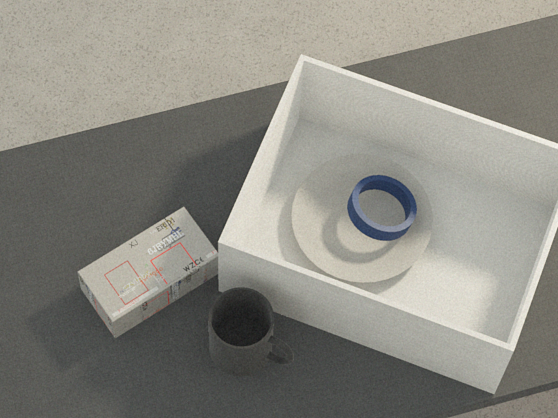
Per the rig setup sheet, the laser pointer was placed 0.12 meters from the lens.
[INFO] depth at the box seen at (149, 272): 2.3 meters
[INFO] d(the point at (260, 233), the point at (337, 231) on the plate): 0.11 meters
